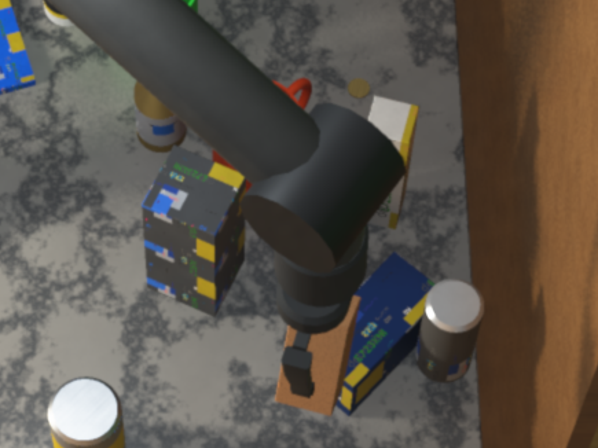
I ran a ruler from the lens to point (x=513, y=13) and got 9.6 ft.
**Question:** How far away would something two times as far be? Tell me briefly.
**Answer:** It works out to 19.2 ft.

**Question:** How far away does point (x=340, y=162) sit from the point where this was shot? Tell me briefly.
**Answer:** The depth is 6.7 ft.

